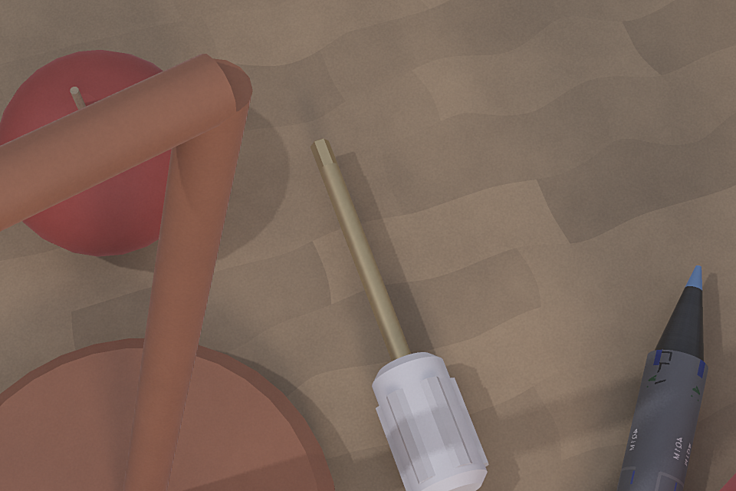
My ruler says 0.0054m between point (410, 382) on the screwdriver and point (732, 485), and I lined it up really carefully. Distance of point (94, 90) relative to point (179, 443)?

0.108m

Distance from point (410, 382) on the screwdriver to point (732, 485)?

0.0054m can't be right. It looks like about 0.108m.

